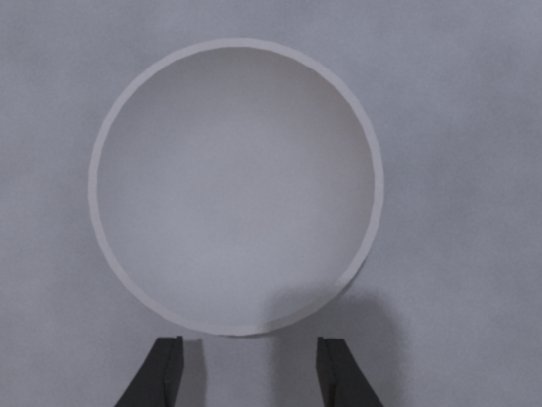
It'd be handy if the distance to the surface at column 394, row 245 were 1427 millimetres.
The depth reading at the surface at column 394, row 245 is 166 millimetres.
